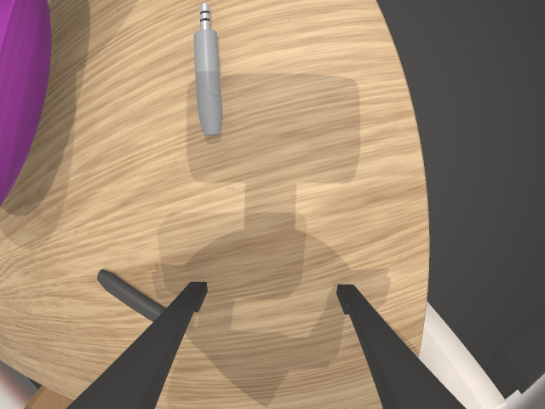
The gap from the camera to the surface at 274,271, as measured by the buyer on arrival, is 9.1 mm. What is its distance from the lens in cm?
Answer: It looks closer to 9.1 centimeters, so I'd double-check that 9.1 mm.
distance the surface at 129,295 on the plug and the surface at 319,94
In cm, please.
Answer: ~11.3 centimeters
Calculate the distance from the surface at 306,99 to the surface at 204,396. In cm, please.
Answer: ~17.3 centimeters
